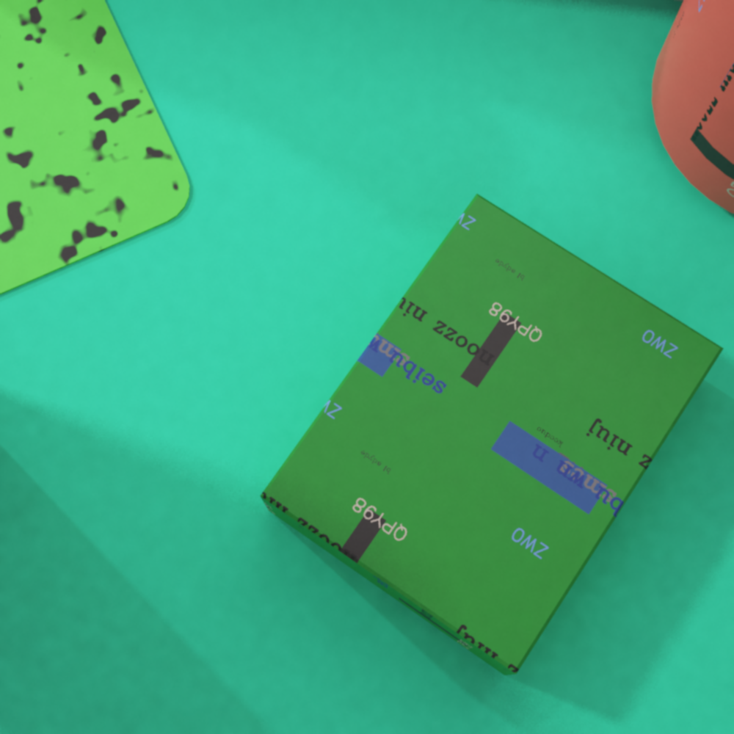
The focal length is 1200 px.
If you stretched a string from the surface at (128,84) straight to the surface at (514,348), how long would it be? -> approximately 13.5 cm
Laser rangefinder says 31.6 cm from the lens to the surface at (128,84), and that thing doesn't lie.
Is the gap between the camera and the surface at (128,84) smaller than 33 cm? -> yes
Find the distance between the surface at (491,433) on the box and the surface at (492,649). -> approximately 4.7 cm
